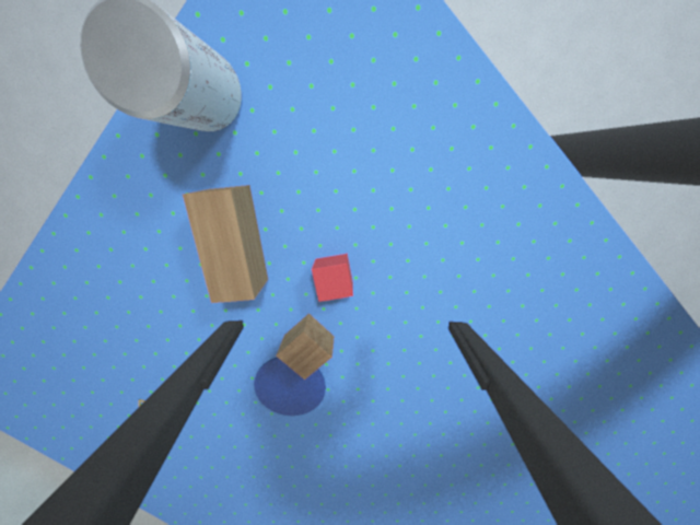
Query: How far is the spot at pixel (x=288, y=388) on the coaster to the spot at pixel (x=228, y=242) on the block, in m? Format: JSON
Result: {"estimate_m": 0.231}
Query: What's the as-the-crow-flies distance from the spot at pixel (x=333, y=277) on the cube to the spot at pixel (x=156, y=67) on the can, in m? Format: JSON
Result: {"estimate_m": 0.223}
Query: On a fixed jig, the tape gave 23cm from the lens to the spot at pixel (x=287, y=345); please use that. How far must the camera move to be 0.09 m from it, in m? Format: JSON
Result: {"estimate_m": 0.14}
